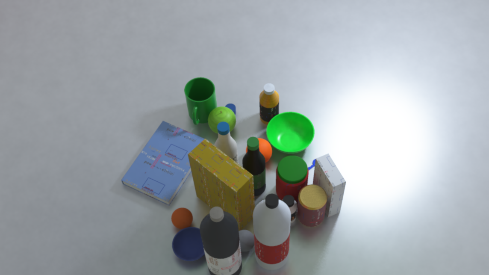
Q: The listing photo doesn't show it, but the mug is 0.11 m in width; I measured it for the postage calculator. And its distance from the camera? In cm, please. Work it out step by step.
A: Physical span ≈ 11.0 cm (as stated)
Opposite edges: (187, 103), (215, 97)
Span in the image = sqrt((215 - 187)^2 + (103 - 97)^2) = 29 px
Focal length ≈ 650 px
Depth = focal length * physical span / span in the image = 650 * 11.0 / 29 = 246.6 cm
